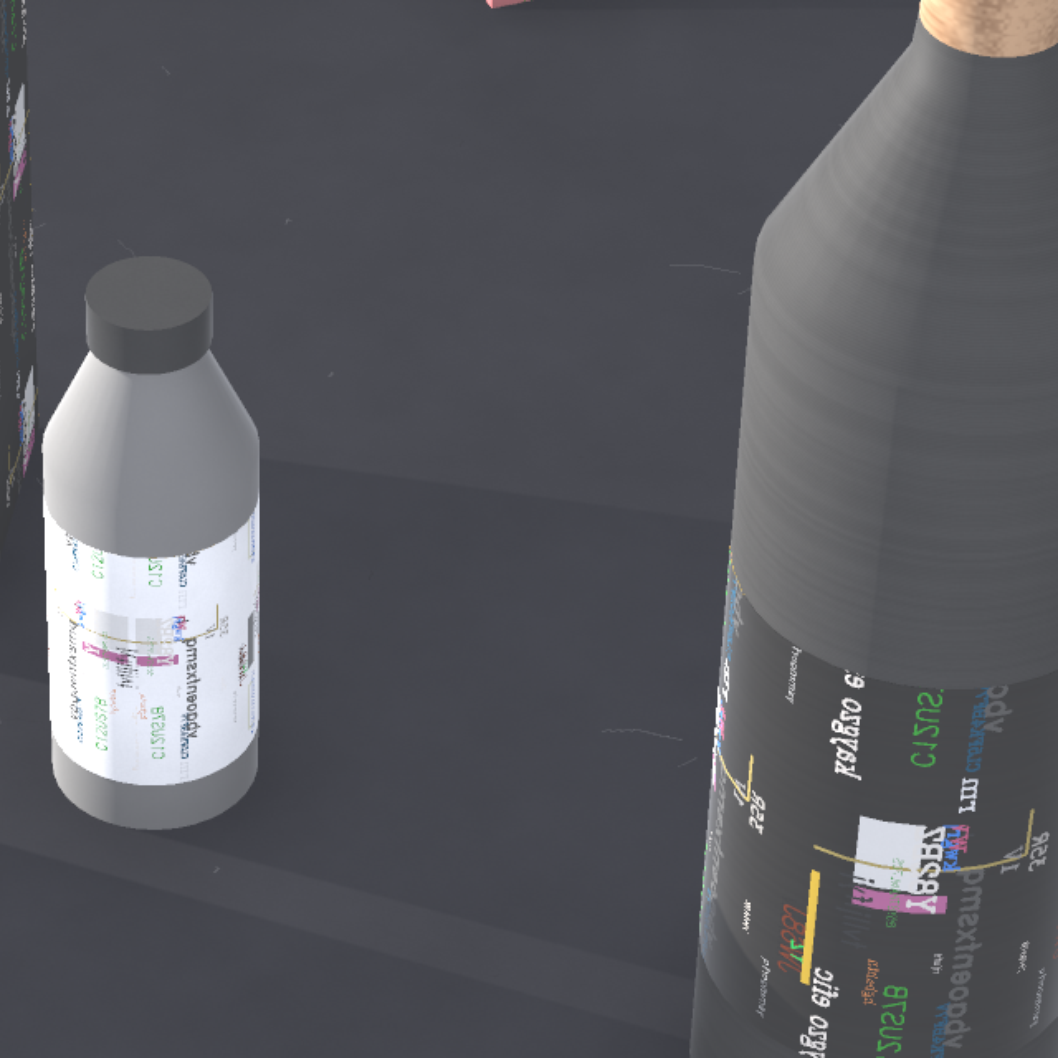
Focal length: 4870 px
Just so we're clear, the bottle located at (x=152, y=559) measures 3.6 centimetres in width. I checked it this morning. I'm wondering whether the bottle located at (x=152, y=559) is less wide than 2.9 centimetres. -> No.
